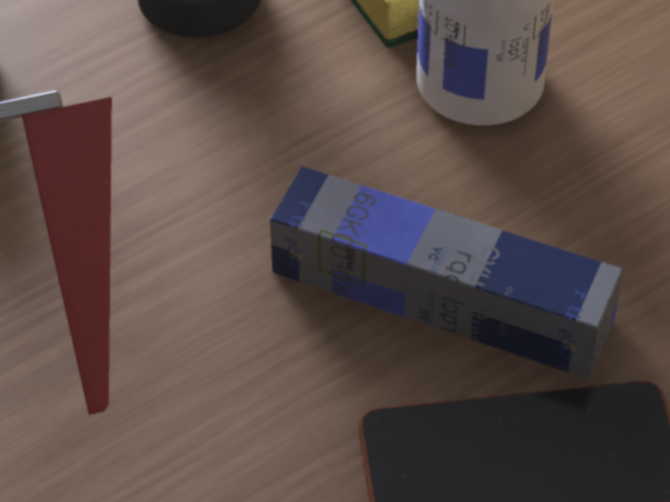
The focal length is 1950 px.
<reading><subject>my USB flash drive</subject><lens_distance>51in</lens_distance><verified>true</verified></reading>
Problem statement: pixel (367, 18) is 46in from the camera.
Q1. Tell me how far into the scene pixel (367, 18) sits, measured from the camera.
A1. 46in

